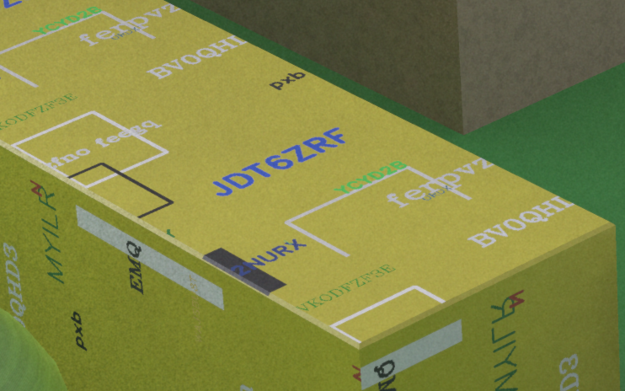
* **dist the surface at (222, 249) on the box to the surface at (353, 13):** 208 mm
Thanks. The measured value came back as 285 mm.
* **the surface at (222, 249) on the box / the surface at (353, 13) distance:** 285 mm
